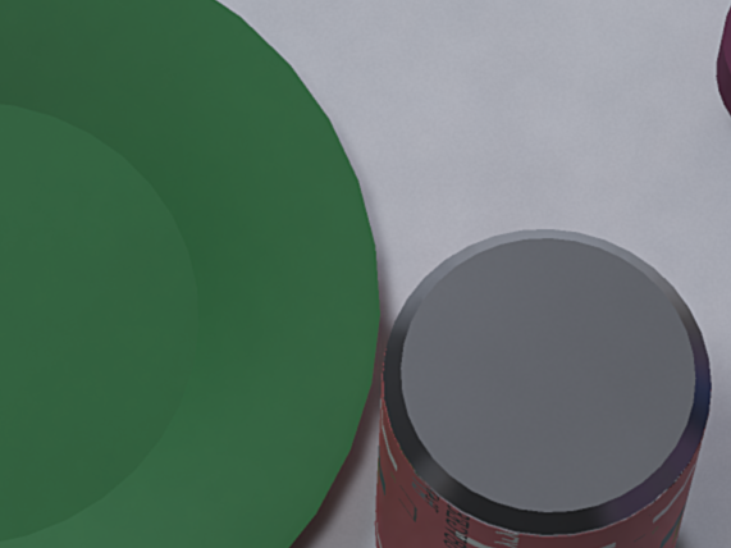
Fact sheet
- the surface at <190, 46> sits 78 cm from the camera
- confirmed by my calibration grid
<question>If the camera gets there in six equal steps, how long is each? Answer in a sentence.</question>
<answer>Going by the figure you gave, it's 13 cm.</answer>
